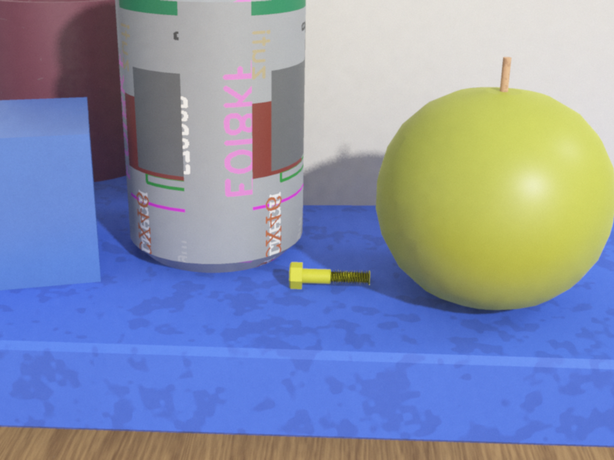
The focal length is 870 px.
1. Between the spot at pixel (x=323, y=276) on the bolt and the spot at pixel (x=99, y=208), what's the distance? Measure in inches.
Approximately 4.6 in
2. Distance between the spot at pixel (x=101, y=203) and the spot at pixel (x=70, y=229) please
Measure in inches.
Approximately 3.2 in
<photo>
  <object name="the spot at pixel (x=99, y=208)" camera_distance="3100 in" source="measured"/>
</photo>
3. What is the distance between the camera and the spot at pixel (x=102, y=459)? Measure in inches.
Approximately 60.9 in
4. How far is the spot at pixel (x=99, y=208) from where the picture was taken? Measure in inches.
It looks closer to 14 in, so I'd double-check that 3100 in.
